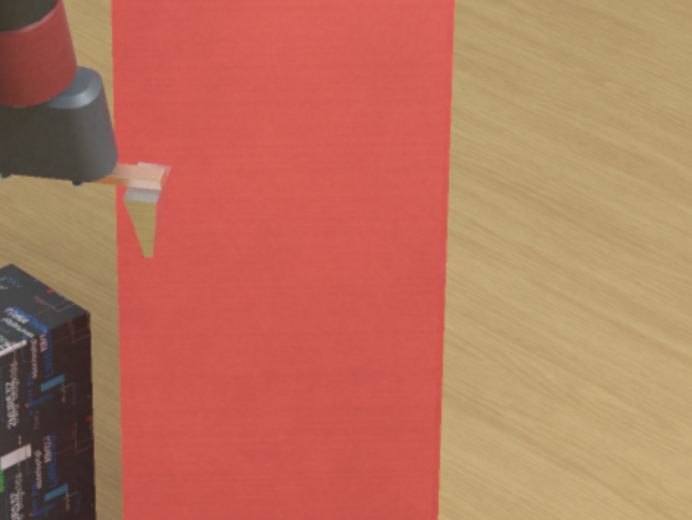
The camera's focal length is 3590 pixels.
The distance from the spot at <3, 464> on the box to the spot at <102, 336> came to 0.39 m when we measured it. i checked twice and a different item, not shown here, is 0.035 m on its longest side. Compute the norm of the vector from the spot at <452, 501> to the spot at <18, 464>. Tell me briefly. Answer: 0.34 m
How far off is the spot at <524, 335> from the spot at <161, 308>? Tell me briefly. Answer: Straight line: 0.61 m.
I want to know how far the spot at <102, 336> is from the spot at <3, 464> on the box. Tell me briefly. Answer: That's given as 0.39 m.
